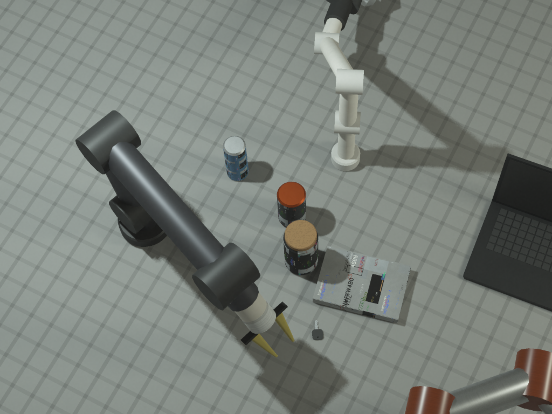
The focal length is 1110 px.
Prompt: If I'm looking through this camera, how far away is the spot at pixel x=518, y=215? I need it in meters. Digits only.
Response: 2.6

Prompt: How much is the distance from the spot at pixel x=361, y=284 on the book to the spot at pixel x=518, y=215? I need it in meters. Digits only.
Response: 0.4

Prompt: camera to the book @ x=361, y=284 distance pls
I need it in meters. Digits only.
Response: 2.5

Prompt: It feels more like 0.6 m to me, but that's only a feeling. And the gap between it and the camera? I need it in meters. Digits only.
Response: 2.5

